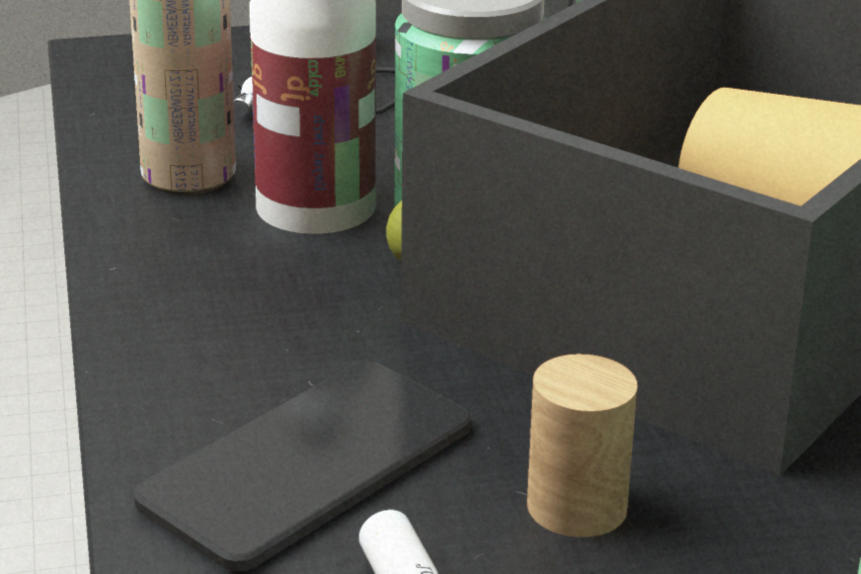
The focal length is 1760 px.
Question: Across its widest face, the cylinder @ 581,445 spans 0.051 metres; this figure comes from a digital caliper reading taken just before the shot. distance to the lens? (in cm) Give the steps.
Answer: Actual size = 5.1 cm, as given
Opposite edges: (530, 442), (631, 448)
Size in the image = √((631 − 530)² + (448 − 442)²) = 101 px
Depth = focal length × actual size ÷ size in the image = 1760 × 5.1 ÷ 101 = 88.9 cm
